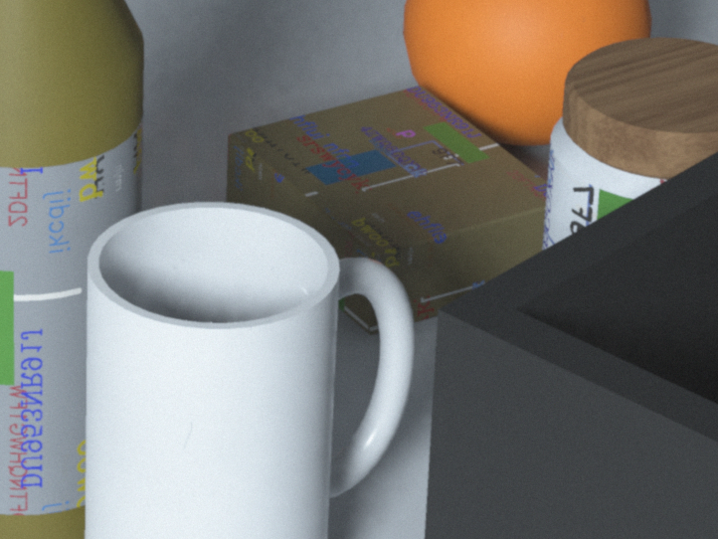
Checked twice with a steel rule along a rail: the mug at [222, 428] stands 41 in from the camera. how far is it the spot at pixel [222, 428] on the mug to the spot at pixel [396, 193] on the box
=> 8.9 in.
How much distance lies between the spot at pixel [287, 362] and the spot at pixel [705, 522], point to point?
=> 4.9 in.
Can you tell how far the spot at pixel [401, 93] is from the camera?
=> 51.6 in.
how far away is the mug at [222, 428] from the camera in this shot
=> 41 in.
